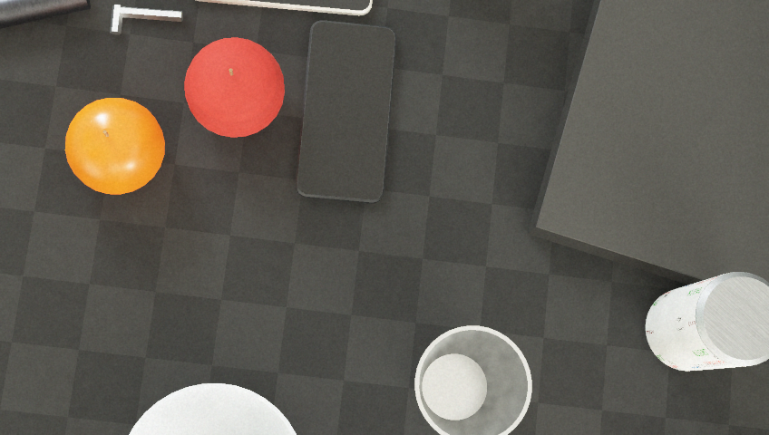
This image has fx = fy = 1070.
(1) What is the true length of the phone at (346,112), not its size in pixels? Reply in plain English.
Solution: Around 14.7 cm long.
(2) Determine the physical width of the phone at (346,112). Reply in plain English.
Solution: Approximately 7 cm.
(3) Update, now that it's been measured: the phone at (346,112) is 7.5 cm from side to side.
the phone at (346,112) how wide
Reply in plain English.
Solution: Using the given value, 7.5 cm.
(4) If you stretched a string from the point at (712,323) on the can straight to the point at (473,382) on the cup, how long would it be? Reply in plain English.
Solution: Straight line: 20.7 cm.
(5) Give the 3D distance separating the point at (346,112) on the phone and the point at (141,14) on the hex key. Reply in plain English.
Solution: It comes to 19.7 cm.
